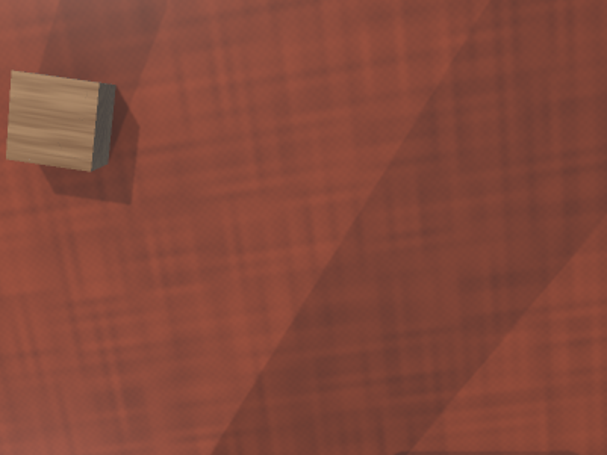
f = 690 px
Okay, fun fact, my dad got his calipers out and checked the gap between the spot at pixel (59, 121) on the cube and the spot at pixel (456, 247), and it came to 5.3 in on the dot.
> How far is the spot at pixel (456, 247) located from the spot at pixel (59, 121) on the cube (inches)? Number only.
5.3
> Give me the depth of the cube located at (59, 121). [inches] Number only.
7.8
